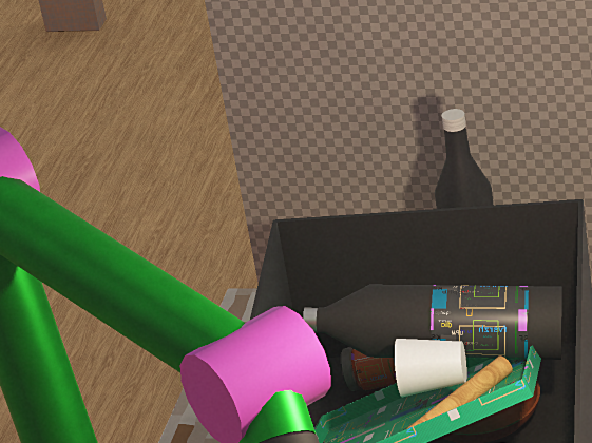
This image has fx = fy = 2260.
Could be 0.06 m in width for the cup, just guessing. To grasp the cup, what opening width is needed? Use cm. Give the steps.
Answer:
Distance from the camera ≈ 261.7 cm
Opposite edges: (395, 367), (465, 367)
Span in pixels = 465 - 395 = 70 px
True span = distance from the camera × span in pixels / focal length = 261.7 × 70 / 2260 = 8.1 cm
